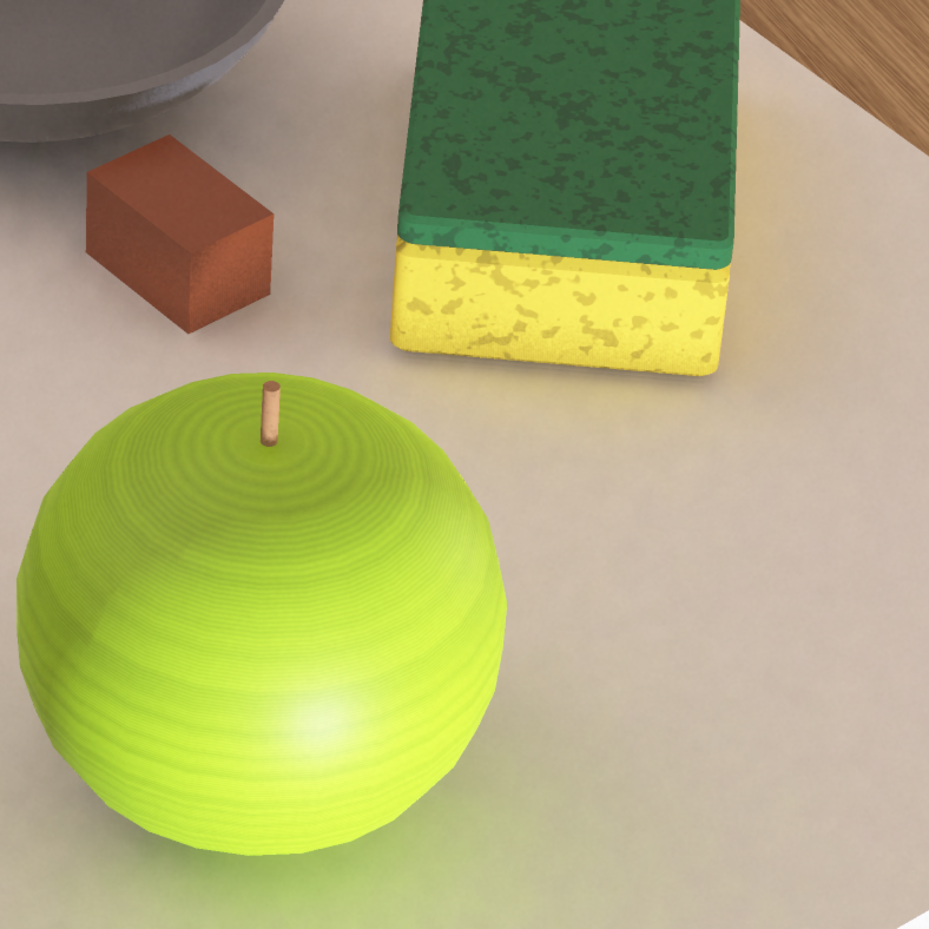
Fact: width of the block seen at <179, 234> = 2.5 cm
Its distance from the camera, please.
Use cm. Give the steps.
True size ≈ 2.5 cm (given)
Edges: (133, 289), (224, 176)
Size in the image = √((224 - 133)² + (289 - 176)²) = 145 px
Focal length ≈ 4710 px
Depth = focal length × true size / size in the image = 4710 × 2.5 / 145 = 81.2 cm
